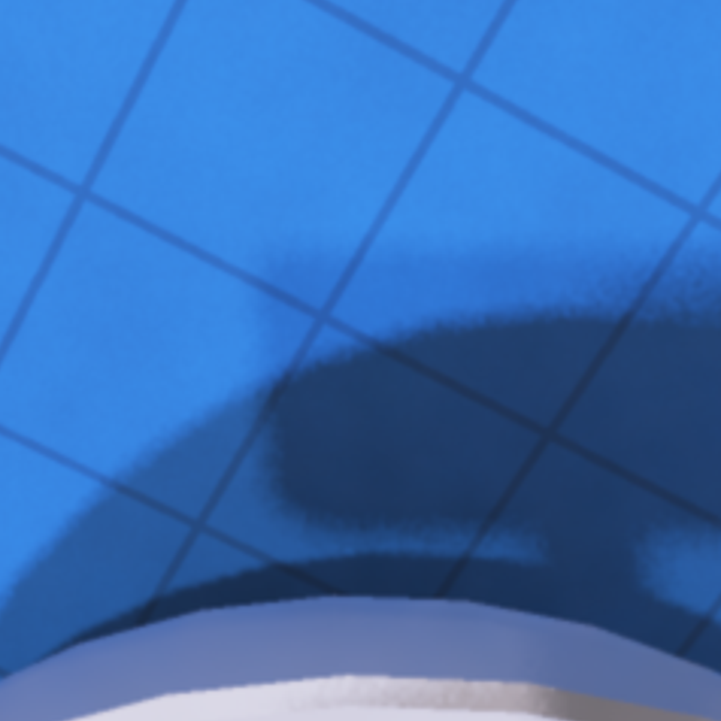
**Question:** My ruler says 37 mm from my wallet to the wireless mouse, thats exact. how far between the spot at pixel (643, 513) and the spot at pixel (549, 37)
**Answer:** about 66 mm

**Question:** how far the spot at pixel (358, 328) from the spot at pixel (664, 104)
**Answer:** about 46 mm

